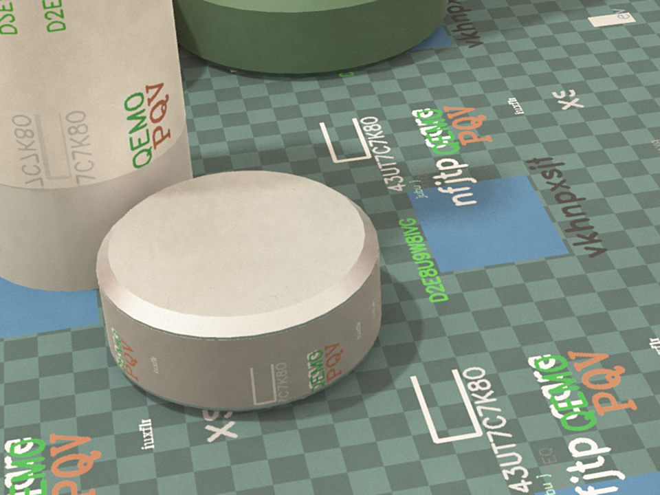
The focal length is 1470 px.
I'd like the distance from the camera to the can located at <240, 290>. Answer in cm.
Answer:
42 cm.
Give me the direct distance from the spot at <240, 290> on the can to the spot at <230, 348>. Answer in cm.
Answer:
1.8 cm.
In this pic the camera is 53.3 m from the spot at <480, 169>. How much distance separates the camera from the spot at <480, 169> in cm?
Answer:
53.3 m can't be right. It looks like about 53.3 cm.
